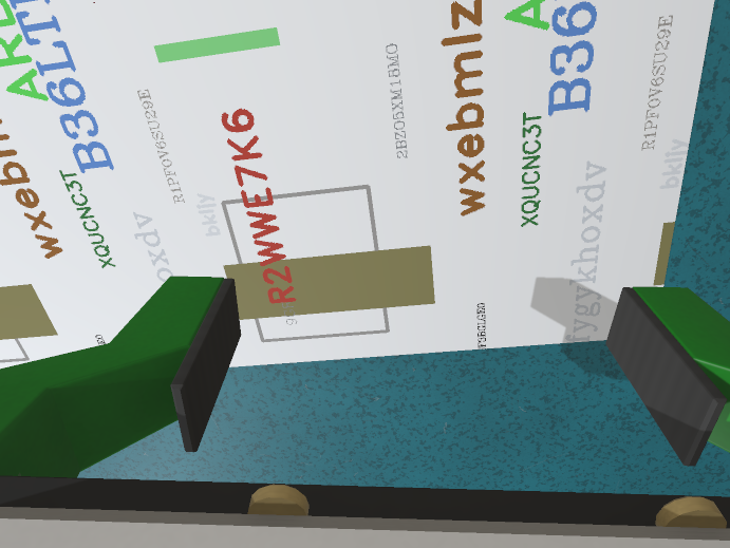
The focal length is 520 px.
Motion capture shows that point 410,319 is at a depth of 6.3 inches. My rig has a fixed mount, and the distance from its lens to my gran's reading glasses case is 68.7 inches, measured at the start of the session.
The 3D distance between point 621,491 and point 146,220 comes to 7.5 inches.
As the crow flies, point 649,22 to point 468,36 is 1.6 inches.
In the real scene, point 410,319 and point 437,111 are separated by 2.5 inches, point to point.
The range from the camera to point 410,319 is 6.3 inches.
